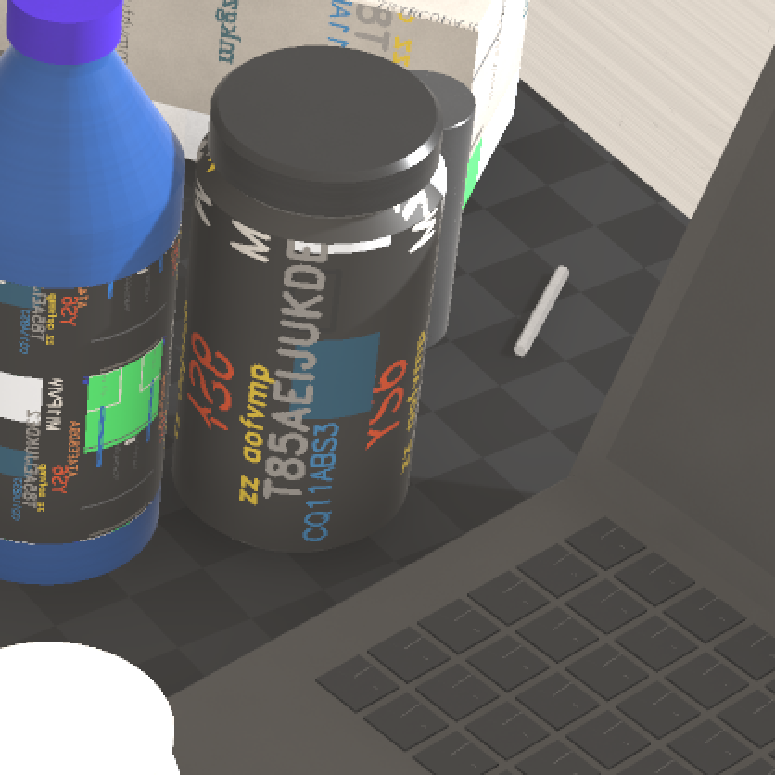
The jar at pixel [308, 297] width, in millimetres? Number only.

67

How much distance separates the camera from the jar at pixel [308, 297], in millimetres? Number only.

1148

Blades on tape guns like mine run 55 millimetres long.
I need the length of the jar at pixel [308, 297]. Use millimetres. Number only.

142

